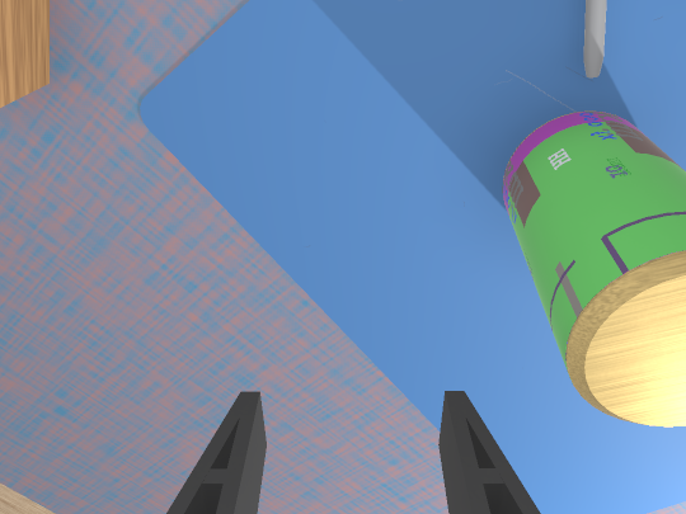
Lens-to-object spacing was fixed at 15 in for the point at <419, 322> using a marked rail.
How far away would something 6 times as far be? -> 90 in
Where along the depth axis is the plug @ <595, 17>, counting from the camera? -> 10.3 in
